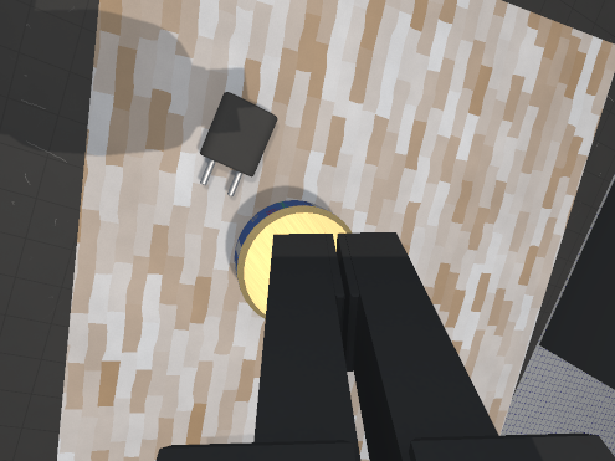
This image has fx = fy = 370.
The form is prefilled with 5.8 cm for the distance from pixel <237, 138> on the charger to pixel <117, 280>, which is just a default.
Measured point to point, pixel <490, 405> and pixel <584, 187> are 22.4 cm apart.
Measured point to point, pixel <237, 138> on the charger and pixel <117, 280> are 12.6 cm apart.
